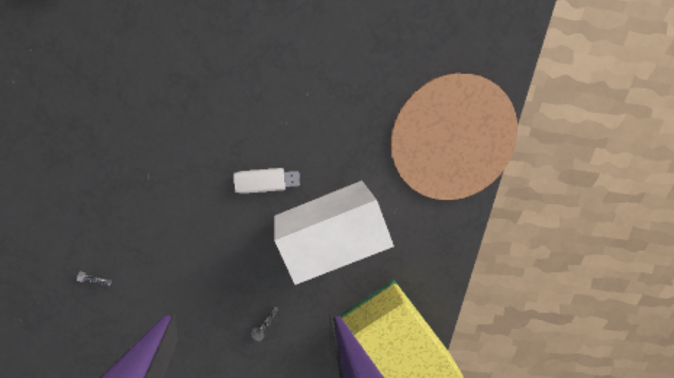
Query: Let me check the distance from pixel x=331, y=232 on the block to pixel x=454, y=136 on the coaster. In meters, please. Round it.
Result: about 0.13 m
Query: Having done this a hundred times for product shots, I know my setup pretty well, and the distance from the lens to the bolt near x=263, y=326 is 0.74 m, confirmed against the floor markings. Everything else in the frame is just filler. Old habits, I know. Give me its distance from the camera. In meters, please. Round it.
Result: 0.74 m
